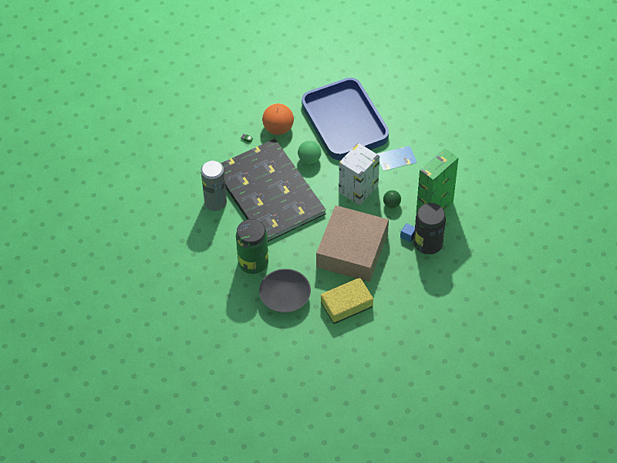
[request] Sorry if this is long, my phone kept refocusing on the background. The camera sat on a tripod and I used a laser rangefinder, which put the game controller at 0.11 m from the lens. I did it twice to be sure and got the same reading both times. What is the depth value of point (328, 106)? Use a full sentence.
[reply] Point (328, 106) is at a depth of 3.7 m.
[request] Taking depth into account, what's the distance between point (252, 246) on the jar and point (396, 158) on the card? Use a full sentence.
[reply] A string stretched from point (252, 246) on the jar to point (396, 158) on the card would measure 0.49 m.
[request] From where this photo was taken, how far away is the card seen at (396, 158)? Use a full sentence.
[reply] The depth of the card seen at (396, 158) is 3.61 m.
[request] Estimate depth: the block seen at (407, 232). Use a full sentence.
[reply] The range from the camera to the block seen at (407, 232) is 3.45 m.
